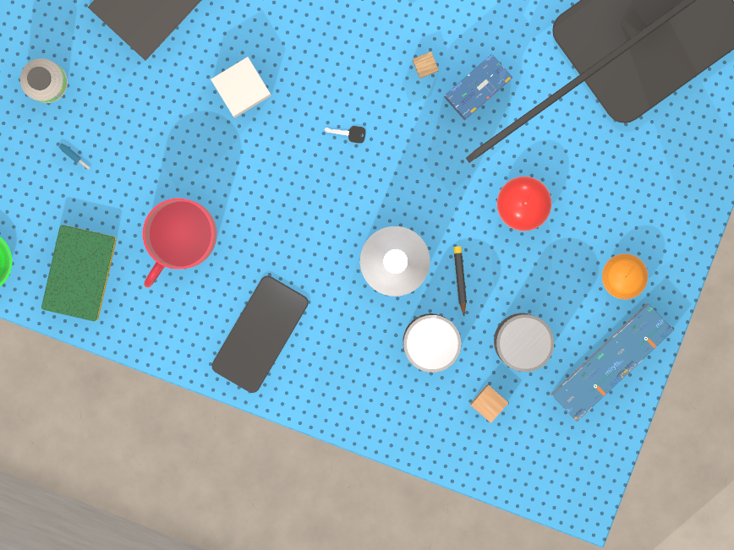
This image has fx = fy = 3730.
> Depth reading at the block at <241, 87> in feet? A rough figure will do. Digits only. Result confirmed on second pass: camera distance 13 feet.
13
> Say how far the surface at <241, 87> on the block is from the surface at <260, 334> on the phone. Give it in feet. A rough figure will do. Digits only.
1
